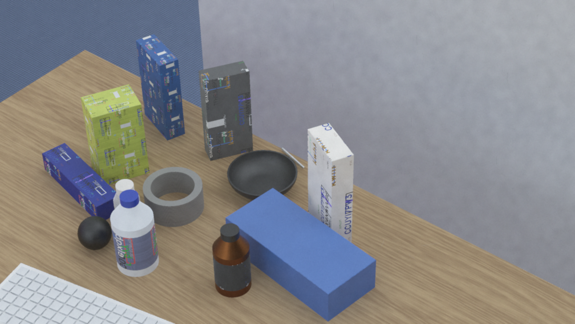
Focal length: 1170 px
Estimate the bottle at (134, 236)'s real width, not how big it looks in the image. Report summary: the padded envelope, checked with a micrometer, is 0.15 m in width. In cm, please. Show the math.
Distance from the camera ≈ 187.3 cm
Endpoints: (112, 236), (155, 229)
Size in the image = √((155 − 112)² + (236 − 229)²) = 44 px
Actual size = distance from the camera × size in the image ÷ focal length = 187.3 × 44 ÷ 1170 = 7.0 cm
